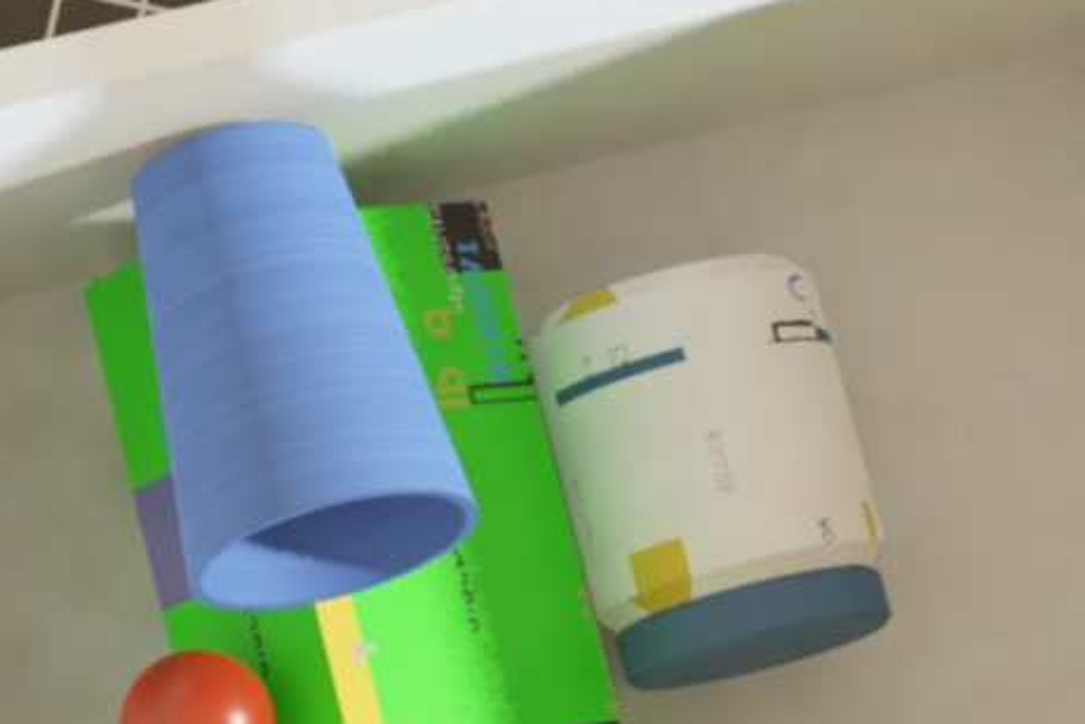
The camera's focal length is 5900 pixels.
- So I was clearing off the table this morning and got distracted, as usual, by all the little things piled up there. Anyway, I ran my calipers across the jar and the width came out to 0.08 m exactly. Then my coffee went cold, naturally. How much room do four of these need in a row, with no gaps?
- That comes to 0.32 m.
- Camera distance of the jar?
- The distance from the camera to the jar is 1.59 m.
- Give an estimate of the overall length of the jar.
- The longest visible dimension of the jar is 0.12 m.
